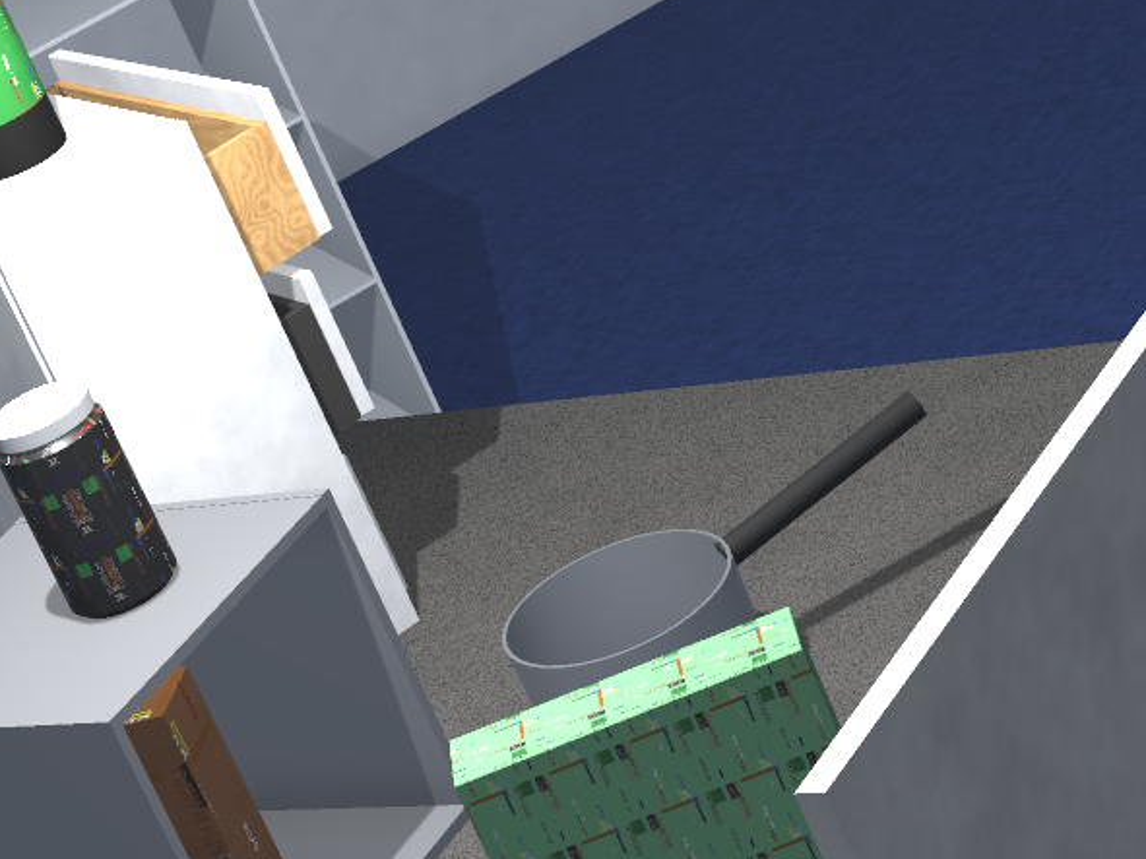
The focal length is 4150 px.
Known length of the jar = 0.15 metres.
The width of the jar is 0.07 metres.
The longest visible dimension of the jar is 0.15 metres.
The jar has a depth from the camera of 2.58 metres.
